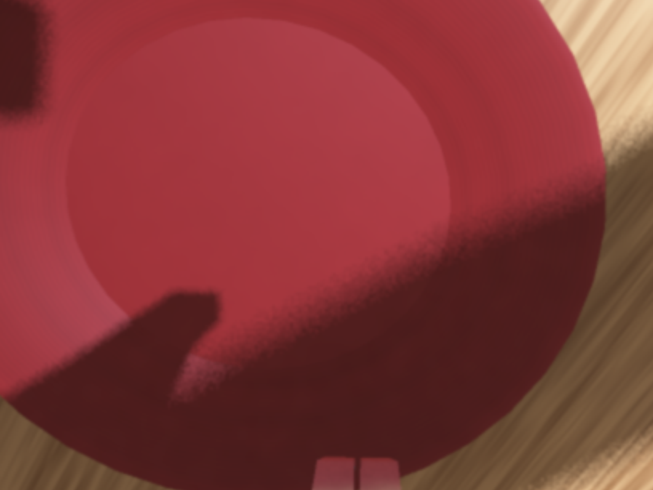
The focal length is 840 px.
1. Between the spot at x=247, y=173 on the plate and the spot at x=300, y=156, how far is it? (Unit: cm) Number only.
1.8
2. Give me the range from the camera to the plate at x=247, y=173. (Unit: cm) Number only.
26.4
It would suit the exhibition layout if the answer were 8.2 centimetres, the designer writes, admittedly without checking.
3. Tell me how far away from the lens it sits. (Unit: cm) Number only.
26.4
